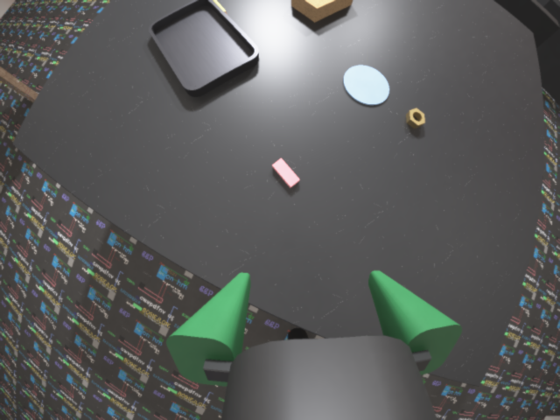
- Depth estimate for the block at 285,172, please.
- Around 42 cm.
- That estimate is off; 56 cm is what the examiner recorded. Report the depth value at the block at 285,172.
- It's 56 cm away.
